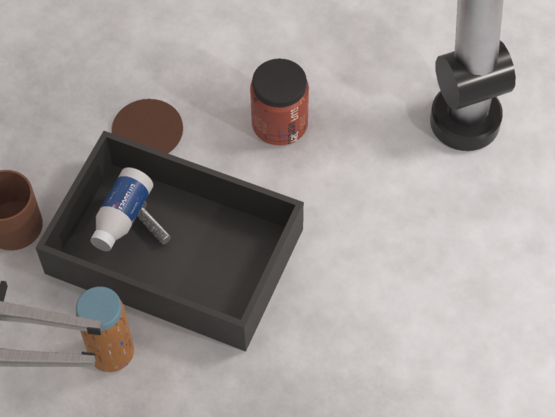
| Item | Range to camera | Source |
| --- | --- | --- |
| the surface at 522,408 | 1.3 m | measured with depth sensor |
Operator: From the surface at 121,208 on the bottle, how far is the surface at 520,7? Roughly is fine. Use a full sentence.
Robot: From the surface at 121,208 on the bottle to the surface at 520,7 it is 0.6 m.
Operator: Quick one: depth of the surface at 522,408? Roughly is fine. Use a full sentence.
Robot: The scene depth at the surface at 522,408 is 1.3 m.
